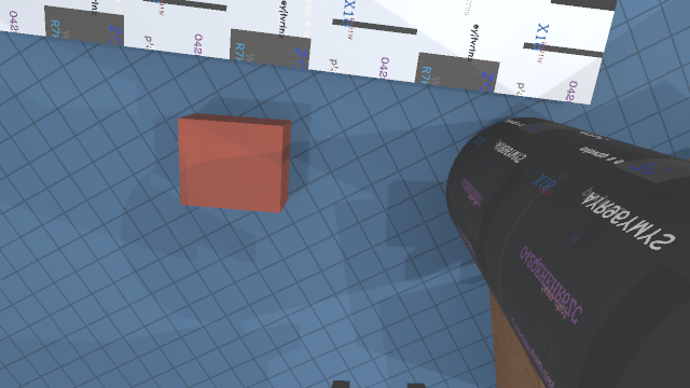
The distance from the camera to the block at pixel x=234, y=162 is 156 mm.
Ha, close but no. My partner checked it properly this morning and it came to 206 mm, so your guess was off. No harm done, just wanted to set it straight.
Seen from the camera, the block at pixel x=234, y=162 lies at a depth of 206 mm.
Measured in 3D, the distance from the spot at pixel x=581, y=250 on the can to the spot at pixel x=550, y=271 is 9 mm.
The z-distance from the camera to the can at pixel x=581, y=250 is 96 mm.
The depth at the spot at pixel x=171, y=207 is 237 mm.
